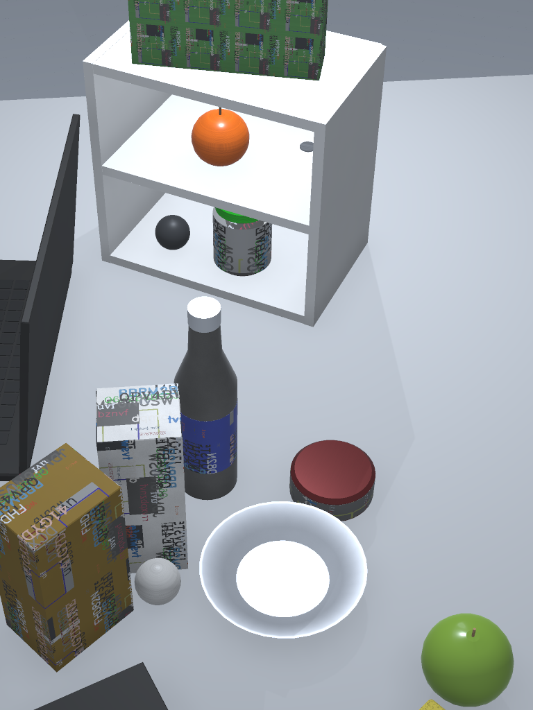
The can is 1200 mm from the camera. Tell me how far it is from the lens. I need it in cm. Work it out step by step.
Depth = 120.0 cm, as given
No estimate is needed, so the answer is 120.0 cm.
